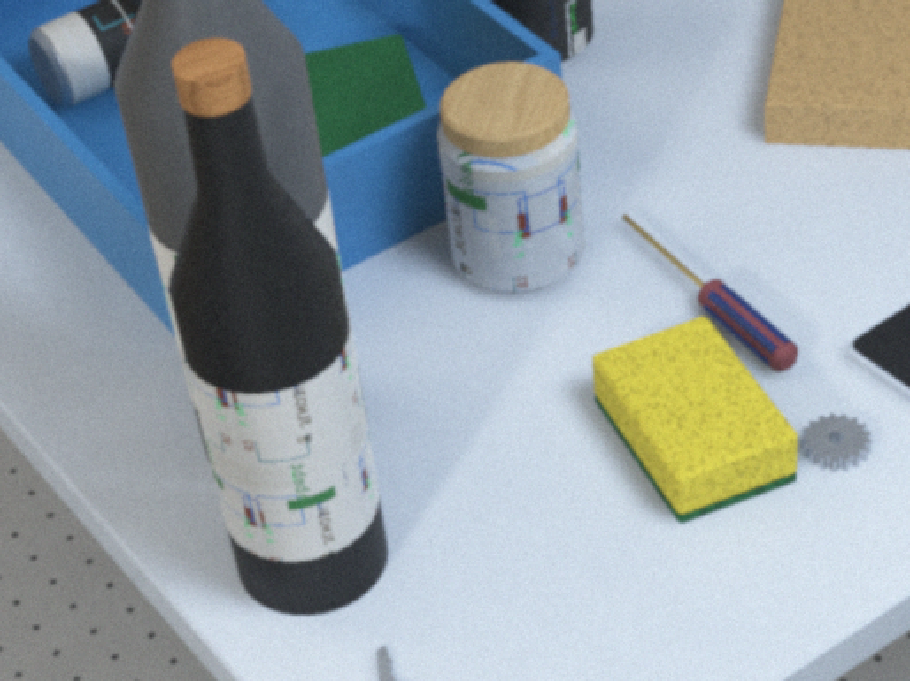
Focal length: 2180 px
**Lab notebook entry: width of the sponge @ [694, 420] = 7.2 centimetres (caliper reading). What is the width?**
7.2 centimetres

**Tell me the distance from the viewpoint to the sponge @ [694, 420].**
107.2 centimetres

